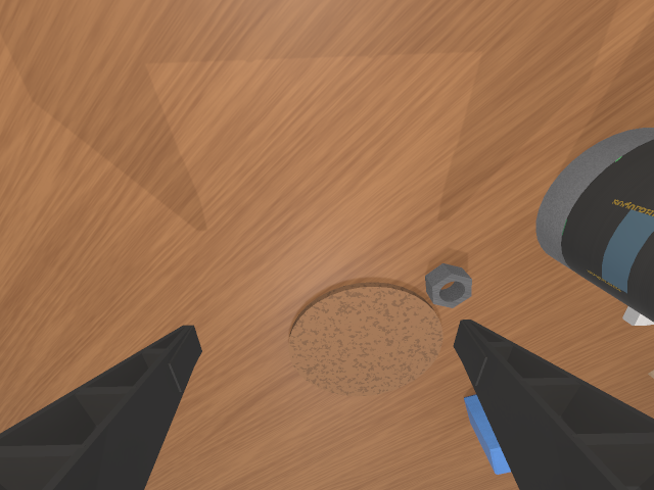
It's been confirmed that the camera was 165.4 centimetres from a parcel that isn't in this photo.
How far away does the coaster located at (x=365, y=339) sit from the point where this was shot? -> ~15.2 centimetres
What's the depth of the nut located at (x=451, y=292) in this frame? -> ~13.8 centimetres
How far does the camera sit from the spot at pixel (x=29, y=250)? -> ~12.4 centimetres
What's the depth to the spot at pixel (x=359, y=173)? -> ~11.2 centimetres
